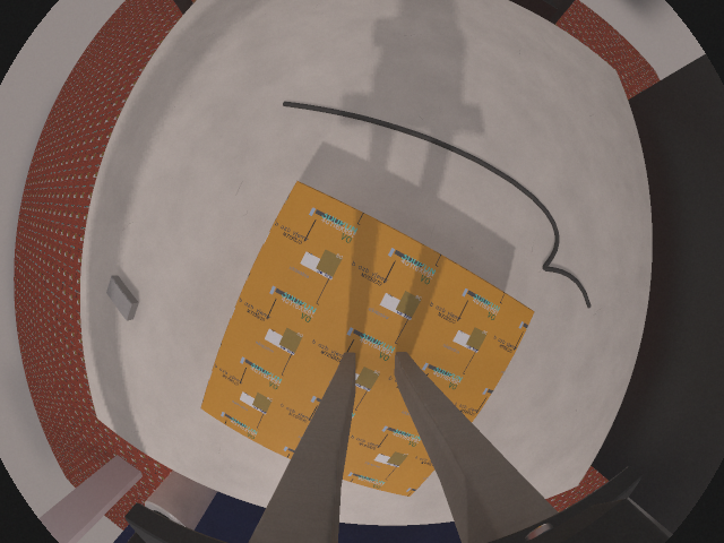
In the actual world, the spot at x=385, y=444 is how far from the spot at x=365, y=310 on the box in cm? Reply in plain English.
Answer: In the real scene, the spot at x=365, y=310 on the box and the spot at x=385, y=444 are separated by 9.4 cm, point to point.
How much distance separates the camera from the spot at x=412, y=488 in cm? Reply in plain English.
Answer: The z-distance from the camera to the spot at x=412, y=488 is 14.2 cm.
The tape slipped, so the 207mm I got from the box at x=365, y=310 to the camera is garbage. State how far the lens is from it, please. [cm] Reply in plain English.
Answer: Along the camera's viewing axis, the box at x=365, y=310 is 14 cm out.
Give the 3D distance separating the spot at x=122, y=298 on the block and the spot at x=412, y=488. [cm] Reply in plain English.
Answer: The spot at x=122, y=298 on the block and the spot at x=412, y=488 are 30.9 cm apart.
